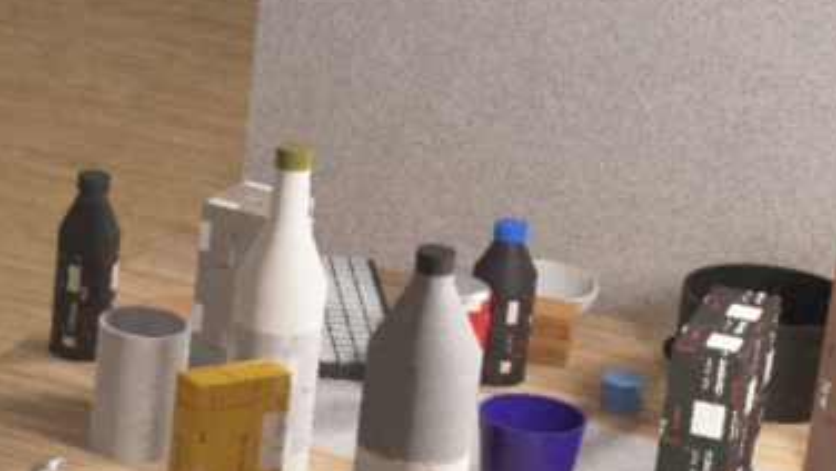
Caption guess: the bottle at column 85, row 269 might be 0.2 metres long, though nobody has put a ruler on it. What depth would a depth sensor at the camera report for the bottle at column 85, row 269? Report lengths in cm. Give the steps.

Real span ≈ 17.7 cm
Opposite edges: (79, 361), (94, 171)
Span in the image = √((94 − 79)² + (361 − 171)²) = 191 px
Focal length ≈ 3690 px
Distance = focal length × real span ÷ span in the image = 3690 × 17.7 ÷ 191 = 342.0 cm
